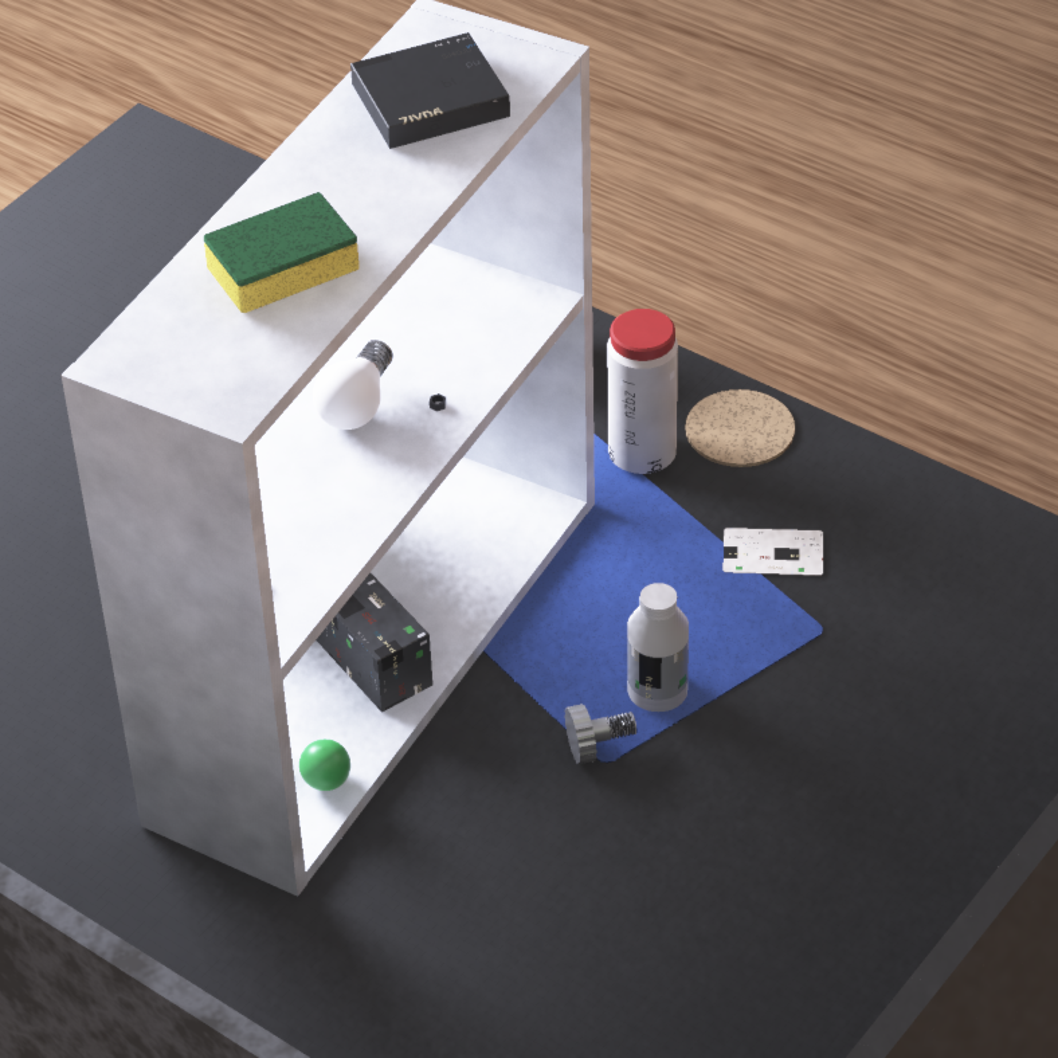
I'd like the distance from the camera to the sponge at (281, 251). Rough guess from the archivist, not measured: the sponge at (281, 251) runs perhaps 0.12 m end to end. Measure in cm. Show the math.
Actual size ~ 10.3 cm
Opposite edges: (215, 277), (348, 226)
Size in the image = sqrt((348 - 215)**2 + (277 - 226)**2) = 142 px
Focal length ~ 3090 px
Distance = focal length * actual size / size in the image = 3090 * 10.3 / 142 = 224.1 cm
